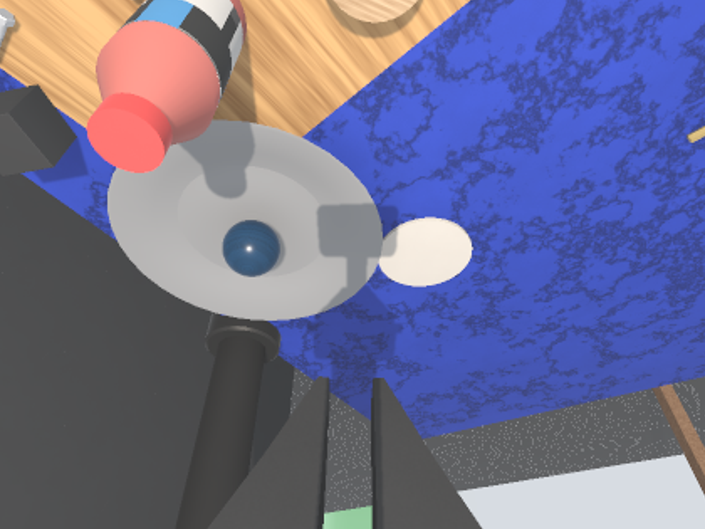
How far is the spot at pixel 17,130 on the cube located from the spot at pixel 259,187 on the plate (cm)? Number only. 16.5
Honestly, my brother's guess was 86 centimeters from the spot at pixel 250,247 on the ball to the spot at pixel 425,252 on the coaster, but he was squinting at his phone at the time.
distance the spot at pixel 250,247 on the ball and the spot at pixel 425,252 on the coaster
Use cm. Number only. 17.1
